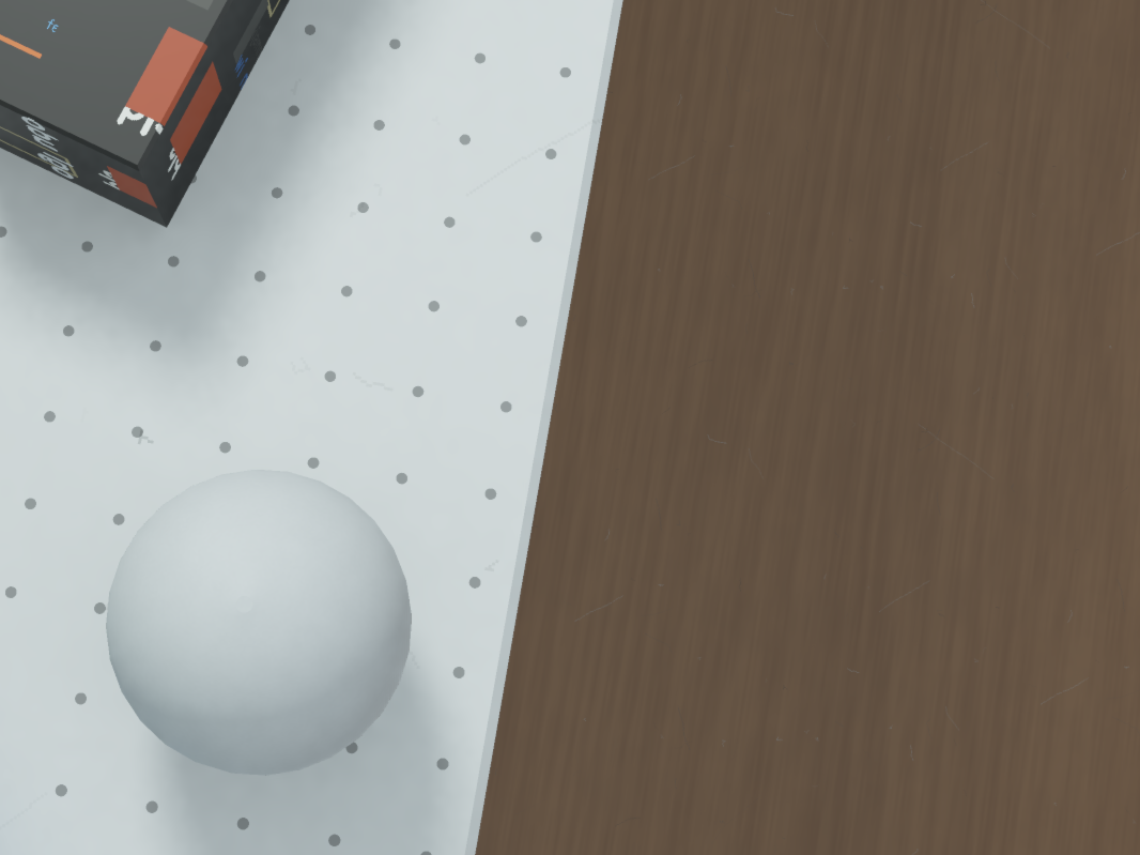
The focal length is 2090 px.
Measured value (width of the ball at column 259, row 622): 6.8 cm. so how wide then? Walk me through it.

Real size = 6.8 cm (given)
No estimate is needed, so the answer is 6.8 cm.
